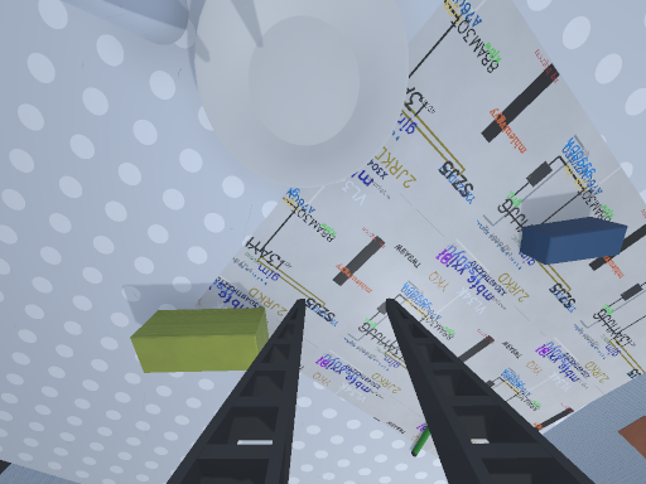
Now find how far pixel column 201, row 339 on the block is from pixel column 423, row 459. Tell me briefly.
About 43.7 cm apart.
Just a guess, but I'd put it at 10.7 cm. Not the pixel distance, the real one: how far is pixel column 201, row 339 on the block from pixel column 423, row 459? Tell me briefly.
Around 43.7 cm, point to point.
